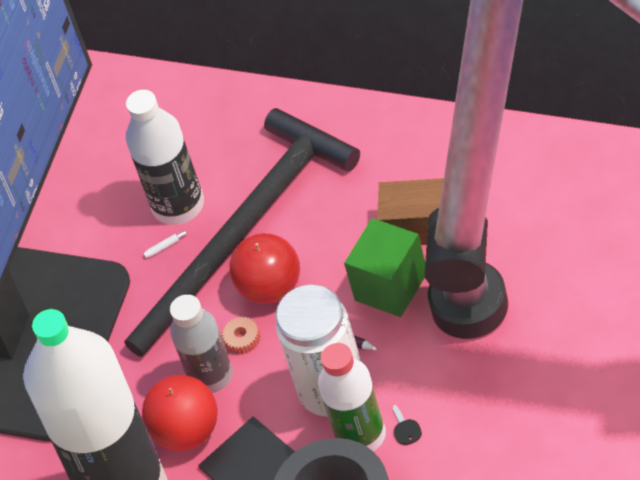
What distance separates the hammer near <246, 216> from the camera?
Roughly 3.01m.
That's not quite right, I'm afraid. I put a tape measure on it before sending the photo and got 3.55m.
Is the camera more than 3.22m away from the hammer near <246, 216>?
yes
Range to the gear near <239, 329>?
It's 3.48m away.
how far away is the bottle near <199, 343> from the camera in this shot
Depth: 3.36m.
